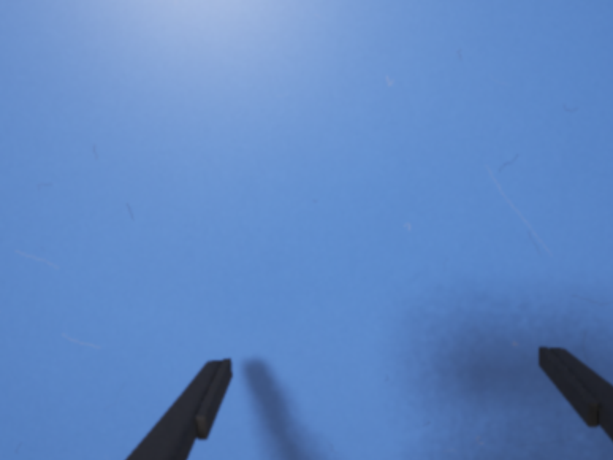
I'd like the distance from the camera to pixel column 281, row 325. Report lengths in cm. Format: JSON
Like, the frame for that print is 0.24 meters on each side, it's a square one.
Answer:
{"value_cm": 17.4}
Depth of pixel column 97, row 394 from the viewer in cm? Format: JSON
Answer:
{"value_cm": 18.3}
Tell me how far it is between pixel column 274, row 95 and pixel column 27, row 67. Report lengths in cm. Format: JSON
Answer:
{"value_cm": 7.5}
